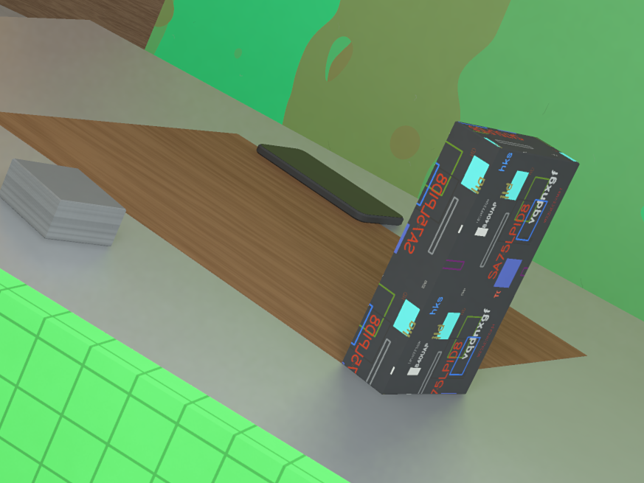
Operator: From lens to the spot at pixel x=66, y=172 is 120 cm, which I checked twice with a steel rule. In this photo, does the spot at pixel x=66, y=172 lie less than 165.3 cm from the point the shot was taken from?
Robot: yes
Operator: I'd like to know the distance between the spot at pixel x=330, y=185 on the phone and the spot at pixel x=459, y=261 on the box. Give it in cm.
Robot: 45.9 cm
